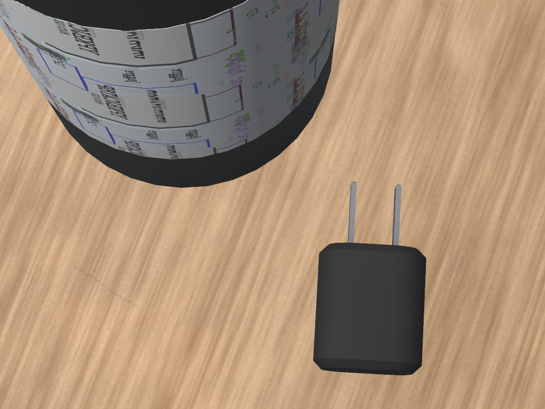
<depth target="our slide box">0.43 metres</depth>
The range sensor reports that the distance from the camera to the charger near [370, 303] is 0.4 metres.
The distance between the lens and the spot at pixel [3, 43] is 0.44 metres.
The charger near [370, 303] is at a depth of 0.4 metres.
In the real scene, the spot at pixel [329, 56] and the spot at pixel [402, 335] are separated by 0.08 metres, point to point.
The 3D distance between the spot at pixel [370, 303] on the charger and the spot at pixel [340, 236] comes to 0.03 metres.
